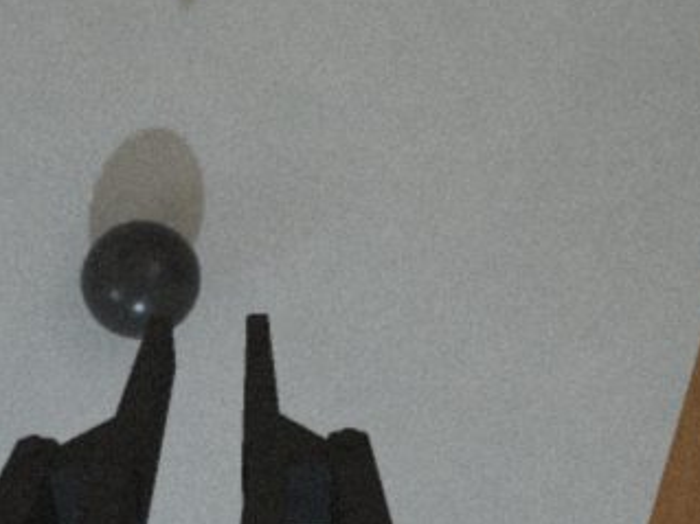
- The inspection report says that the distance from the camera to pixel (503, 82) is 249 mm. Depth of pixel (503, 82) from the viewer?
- 249 mm
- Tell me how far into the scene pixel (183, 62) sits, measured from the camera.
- 201 mm
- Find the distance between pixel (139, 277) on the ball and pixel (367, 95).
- 100 mm
